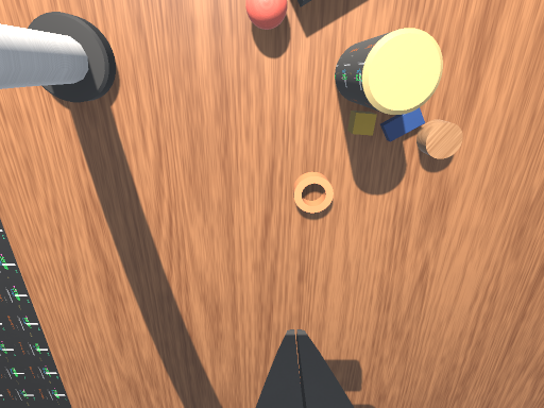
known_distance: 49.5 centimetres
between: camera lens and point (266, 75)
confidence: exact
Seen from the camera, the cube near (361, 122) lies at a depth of 49.3 centimetres.
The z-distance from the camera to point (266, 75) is 49.5 centimetres.
